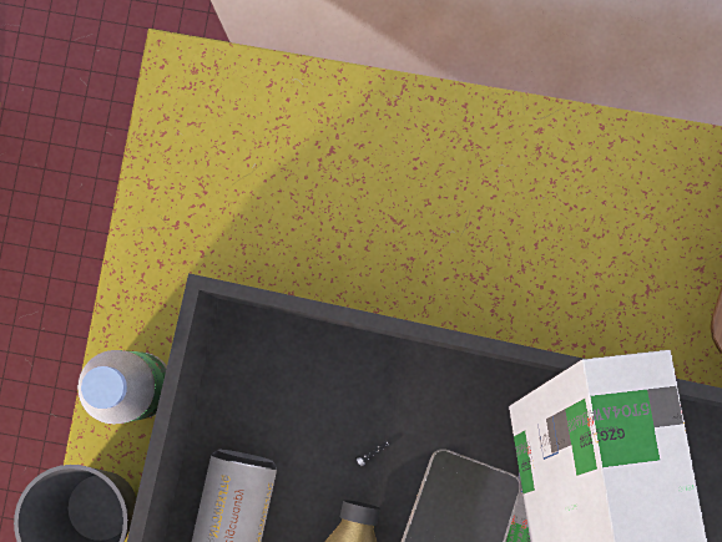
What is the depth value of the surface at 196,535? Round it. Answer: about 40 inches
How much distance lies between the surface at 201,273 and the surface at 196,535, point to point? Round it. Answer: about 8 inches
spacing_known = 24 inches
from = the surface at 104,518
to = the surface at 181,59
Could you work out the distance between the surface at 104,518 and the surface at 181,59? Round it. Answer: 24 inches
